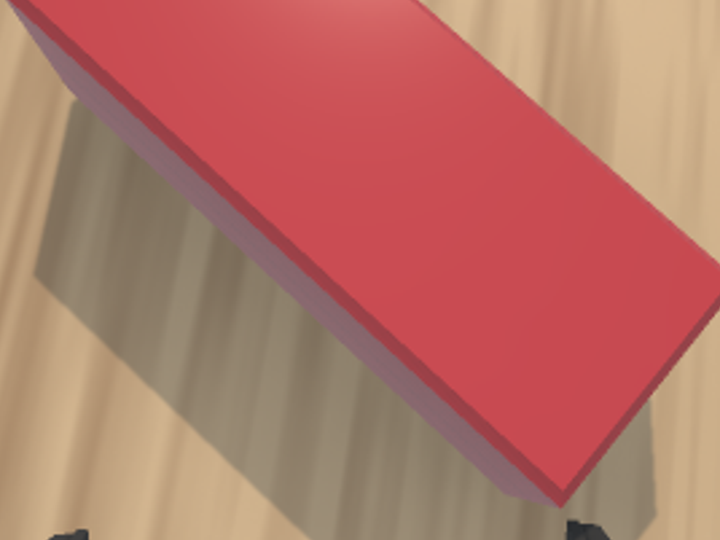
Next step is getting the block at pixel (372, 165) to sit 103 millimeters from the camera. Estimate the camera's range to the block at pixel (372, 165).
97 millimeters.
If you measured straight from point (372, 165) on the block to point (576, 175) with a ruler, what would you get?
24 millimeters.
